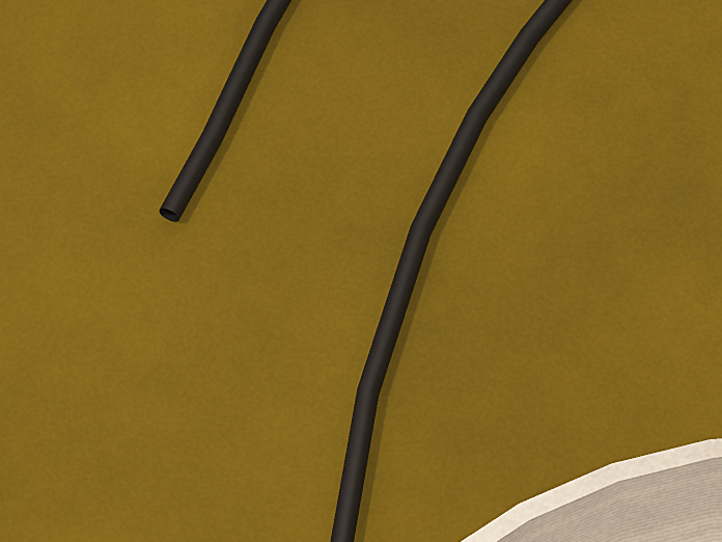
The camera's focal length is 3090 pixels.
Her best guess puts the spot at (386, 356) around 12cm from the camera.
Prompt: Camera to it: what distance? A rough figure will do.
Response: 52cm.

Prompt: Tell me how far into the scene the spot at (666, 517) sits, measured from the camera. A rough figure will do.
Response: 47cm.

